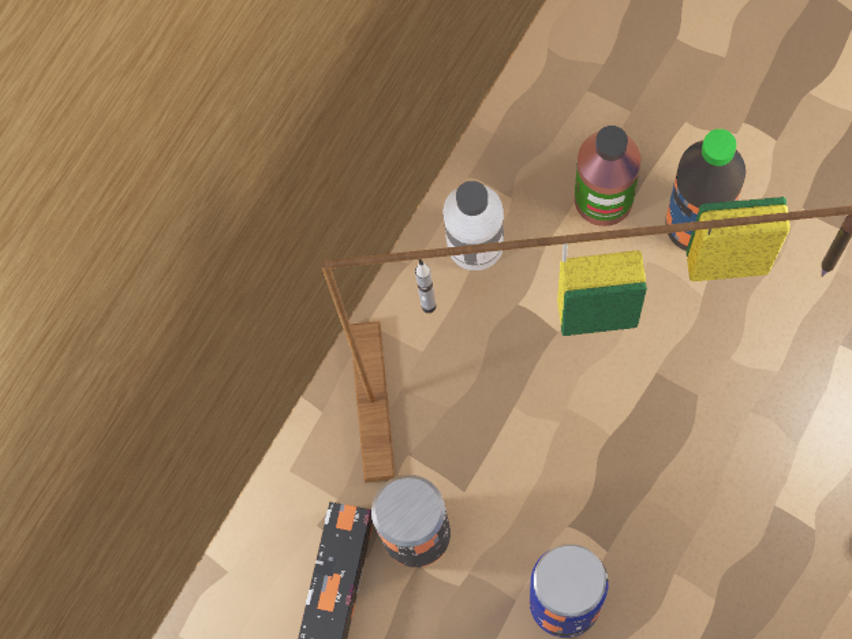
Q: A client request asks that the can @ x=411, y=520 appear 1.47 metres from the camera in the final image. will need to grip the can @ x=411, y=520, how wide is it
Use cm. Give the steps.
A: Depth ~ 139.0 cm
Edge pixels: (380, 537), (444, 504)
Apparent size = sqrt((444 - 380)**2 + (537 - 504)**2) = 72 px
Focal length ~ 1560 px
Real size = depth * apparent size / focal length = 139.0 * 72 / 1560 = 6.4 cm
